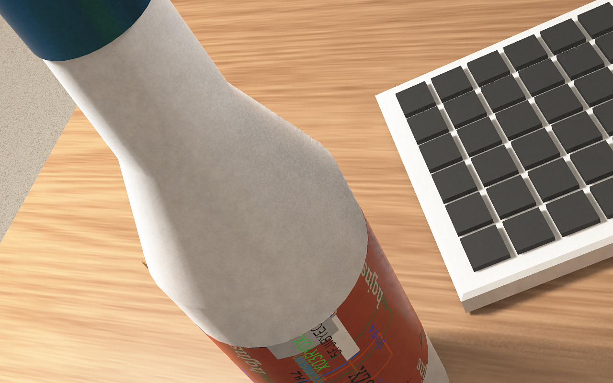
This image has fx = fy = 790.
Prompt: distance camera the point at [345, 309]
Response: About 22.1 cm from the camera.

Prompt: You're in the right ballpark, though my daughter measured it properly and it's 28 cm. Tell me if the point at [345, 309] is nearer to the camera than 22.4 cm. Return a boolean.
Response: False

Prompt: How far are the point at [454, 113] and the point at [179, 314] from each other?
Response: 20.7 cm

